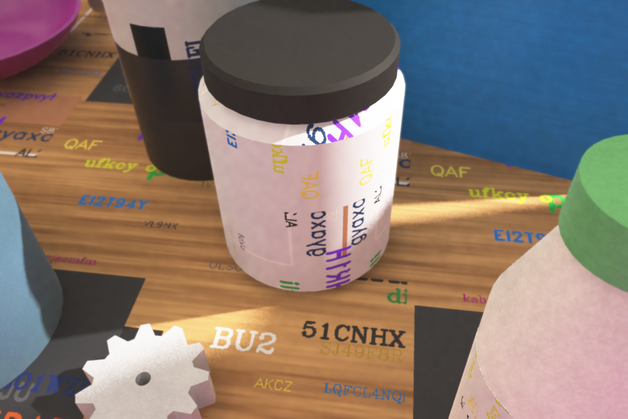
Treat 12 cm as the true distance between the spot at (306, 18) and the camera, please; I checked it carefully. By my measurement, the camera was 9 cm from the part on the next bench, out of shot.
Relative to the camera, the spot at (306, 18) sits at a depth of 12 cm.
